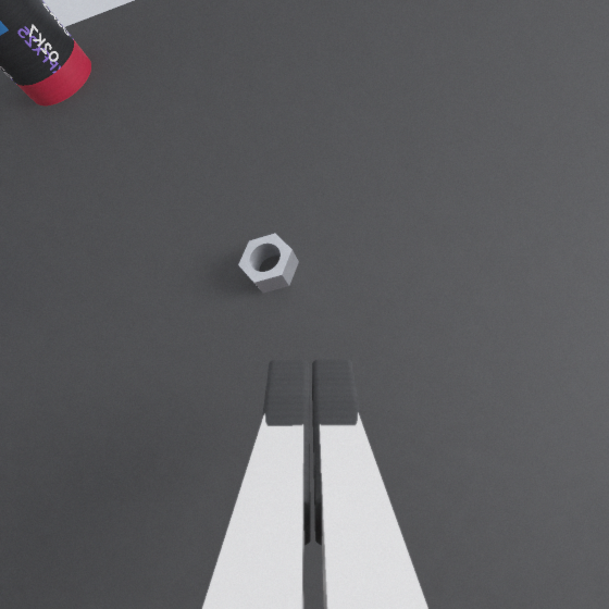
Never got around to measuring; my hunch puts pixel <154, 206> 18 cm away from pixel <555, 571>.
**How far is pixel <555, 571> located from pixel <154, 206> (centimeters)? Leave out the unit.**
20.5

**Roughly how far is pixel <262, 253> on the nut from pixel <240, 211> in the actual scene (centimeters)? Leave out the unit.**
3

